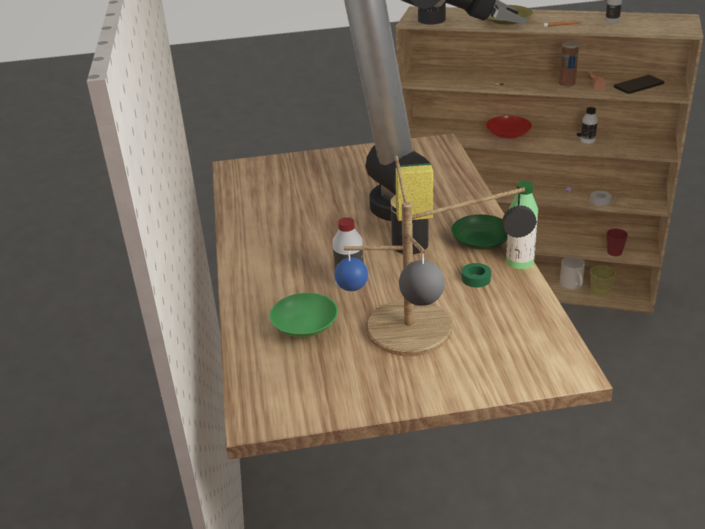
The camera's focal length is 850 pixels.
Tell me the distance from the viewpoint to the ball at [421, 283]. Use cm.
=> 119.7 centimetres
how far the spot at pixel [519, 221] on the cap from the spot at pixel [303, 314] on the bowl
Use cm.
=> 42.7 centimetres
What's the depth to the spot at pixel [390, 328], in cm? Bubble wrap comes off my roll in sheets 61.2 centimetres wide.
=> 147.6 centimetres
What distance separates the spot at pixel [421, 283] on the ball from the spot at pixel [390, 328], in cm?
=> 29.3 centimetres
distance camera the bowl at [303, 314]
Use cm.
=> 153.7 centimetres
